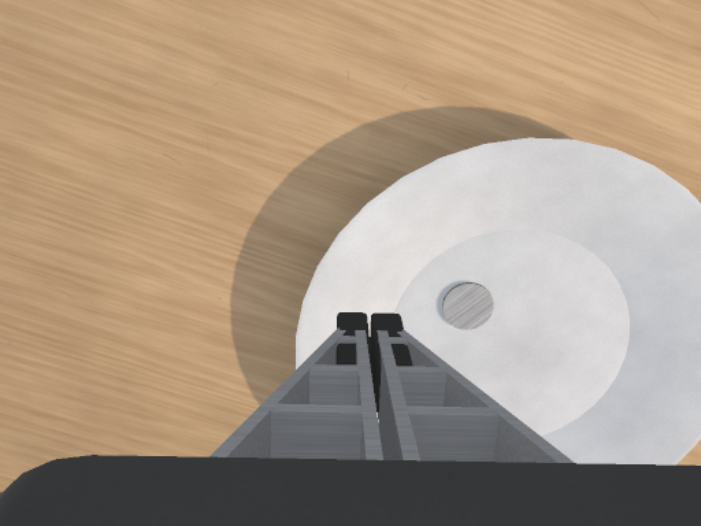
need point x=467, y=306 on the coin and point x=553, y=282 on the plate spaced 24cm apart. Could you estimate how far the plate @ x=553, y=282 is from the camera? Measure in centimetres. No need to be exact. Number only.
29
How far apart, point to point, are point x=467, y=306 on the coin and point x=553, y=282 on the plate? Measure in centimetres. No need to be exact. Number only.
4
